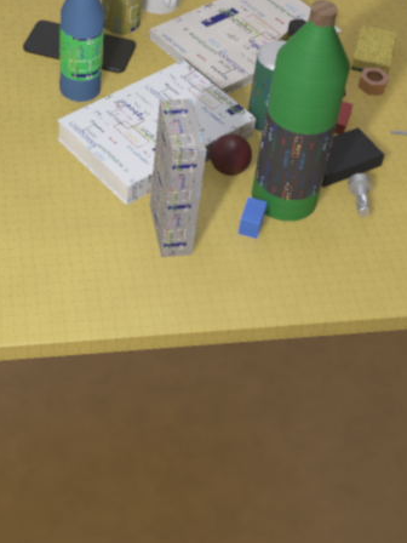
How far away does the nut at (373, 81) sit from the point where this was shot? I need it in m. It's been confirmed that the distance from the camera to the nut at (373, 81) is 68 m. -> That 68 m doesn't fit this picture. I'd estimate 1.63 m.
